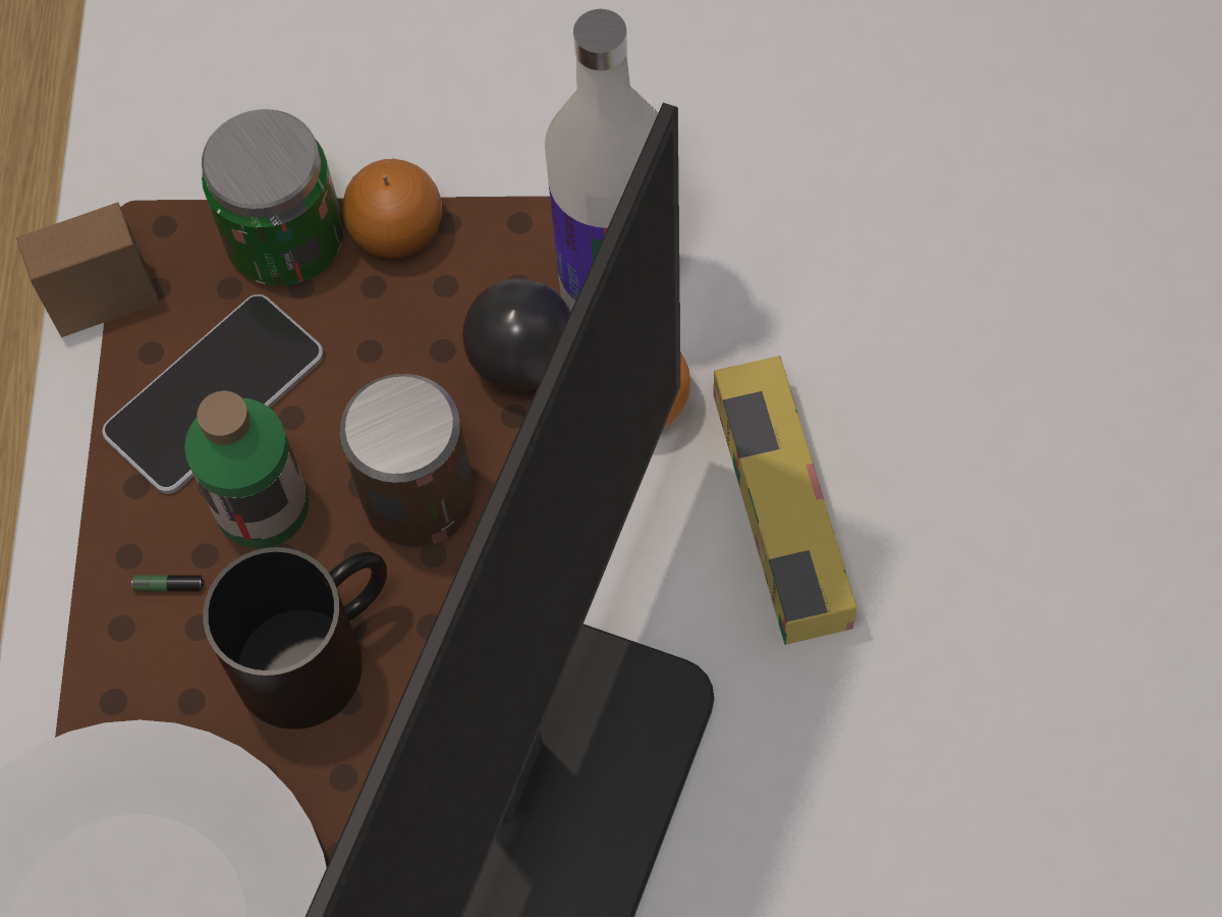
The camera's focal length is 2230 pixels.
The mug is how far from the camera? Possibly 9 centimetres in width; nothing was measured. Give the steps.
Actual size ≈ 9.1 cm
Edges: (205, 633), (356, 642)
Apparent size = √((356 − 205)² + (642 − 633)²) = 151 px
Distance = focal length × actual size ÷ apparent size = 2230 × 9.1 ÷ 151 = 134.4 cm
